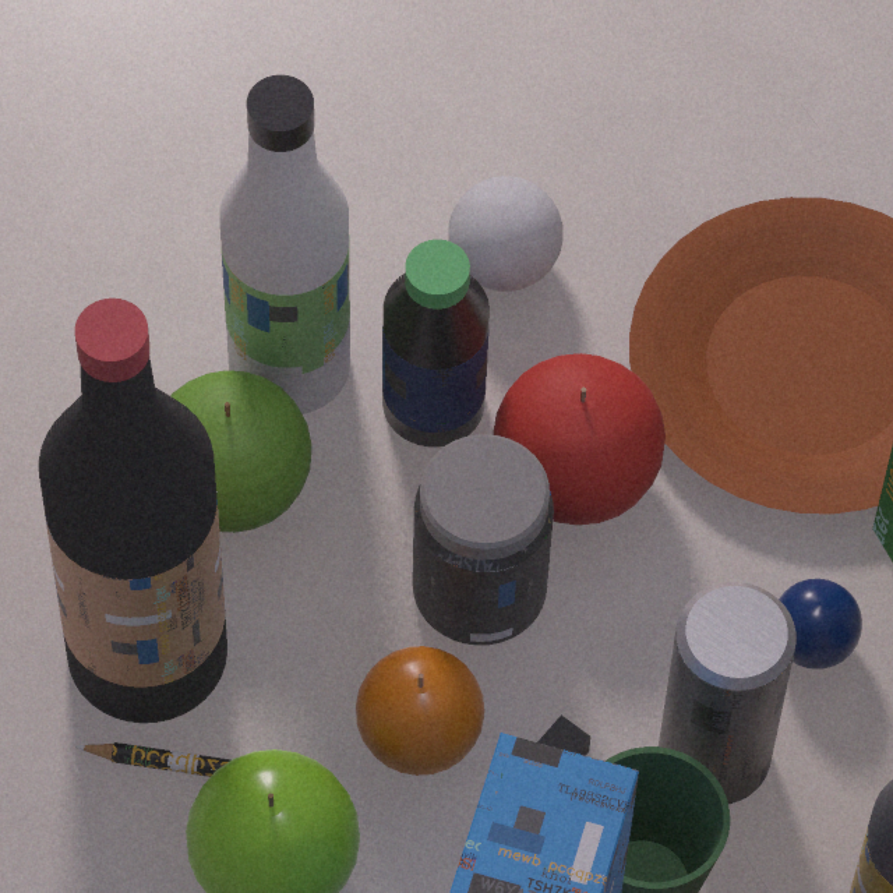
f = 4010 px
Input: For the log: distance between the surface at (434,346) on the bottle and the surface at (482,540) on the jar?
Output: Estimated: 0.11 meters.
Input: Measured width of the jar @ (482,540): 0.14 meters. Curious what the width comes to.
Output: 0.14 meters wide.
